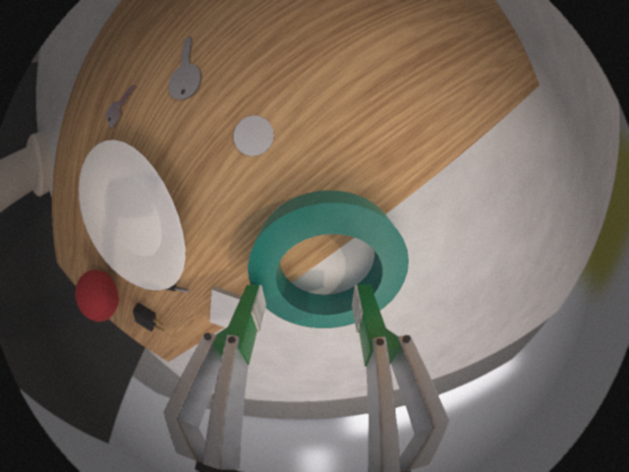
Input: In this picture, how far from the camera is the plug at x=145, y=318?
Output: 187 millimetres
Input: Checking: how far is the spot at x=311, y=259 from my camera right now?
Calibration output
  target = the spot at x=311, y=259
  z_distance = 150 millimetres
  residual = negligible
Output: 150 millimetres
